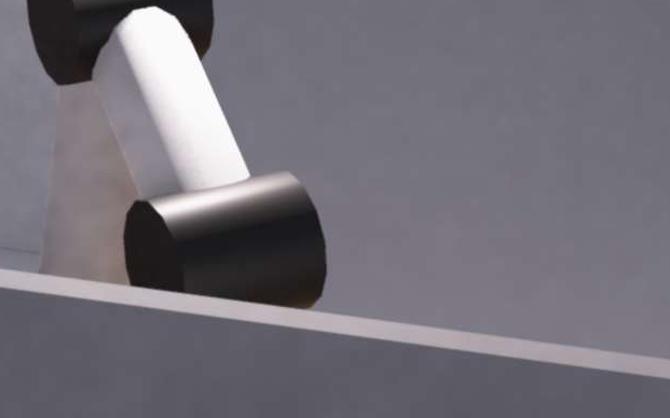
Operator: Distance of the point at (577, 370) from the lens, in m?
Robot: 1.24
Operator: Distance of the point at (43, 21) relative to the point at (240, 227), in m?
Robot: 0.27
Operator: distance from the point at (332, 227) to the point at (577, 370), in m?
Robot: 2.96
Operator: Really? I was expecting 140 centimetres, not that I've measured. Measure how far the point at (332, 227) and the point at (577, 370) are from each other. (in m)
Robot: 2.96
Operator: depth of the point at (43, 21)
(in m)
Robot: 1.7
